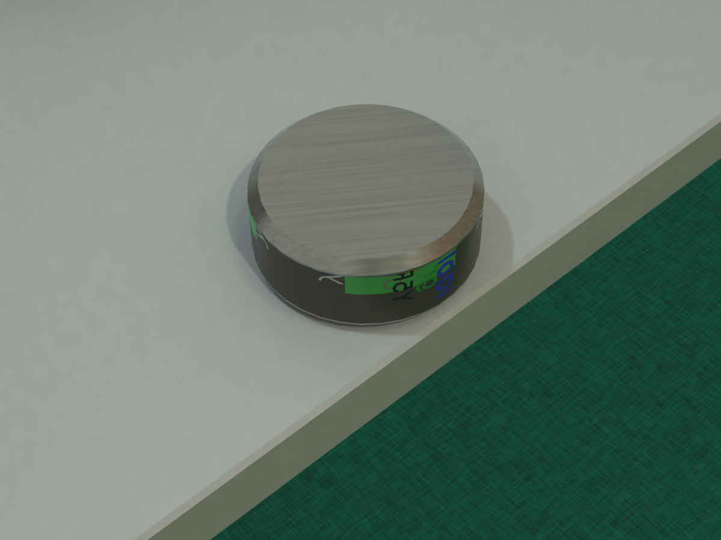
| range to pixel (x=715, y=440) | 1332 mm. |
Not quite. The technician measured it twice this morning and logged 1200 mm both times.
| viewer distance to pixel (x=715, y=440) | 1200 mm. |
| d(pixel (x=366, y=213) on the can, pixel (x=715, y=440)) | 818 mm. |
